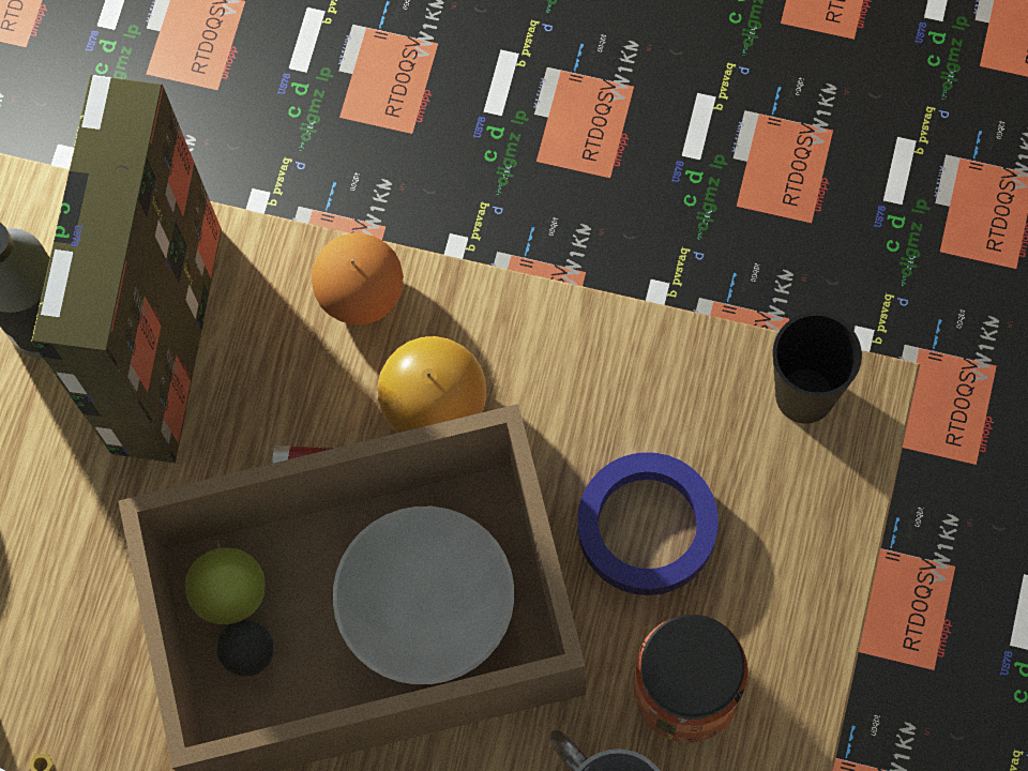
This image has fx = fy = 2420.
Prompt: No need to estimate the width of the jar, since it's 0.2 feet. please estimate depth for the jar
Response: Around 4.3 feet.

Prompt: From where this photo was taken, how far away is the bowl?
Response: Around 4.6 feet.

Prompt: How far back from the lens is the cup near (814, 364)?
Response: Around 4.7 feet.

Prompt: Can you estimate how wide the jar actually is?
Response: 0.2 feet.

